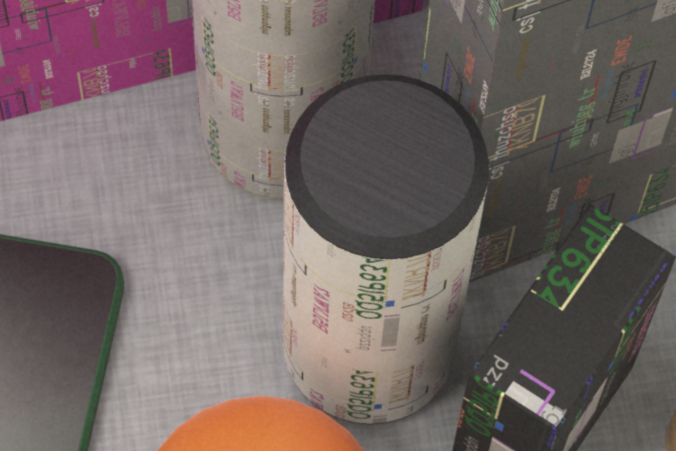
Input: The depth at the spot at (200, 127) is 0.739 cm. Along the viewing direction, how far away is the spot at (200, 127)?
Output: Roughly 0.739 metres. The 0.739 cm figure must have the wrong number or unit.
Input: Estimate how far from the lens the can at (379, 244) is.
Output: About 0.59 metres.
